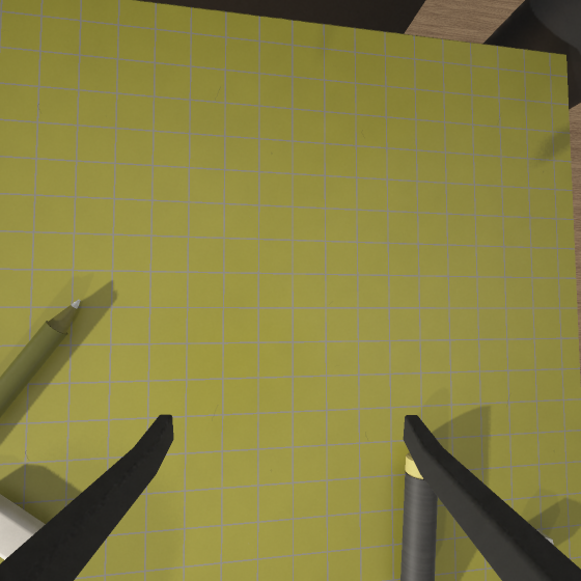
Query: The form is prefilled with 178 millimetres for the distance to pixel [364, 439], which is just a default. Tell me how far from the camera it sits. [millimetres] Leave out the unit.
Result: 218
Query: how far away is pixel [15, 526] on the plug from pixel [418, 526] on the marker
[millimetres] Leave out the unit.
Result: 189
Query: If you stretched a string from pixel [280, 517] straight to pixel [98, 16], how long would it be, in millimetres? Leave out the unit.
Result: 274
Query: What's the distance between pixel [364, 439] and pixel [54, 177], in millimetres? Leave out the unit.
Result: 208
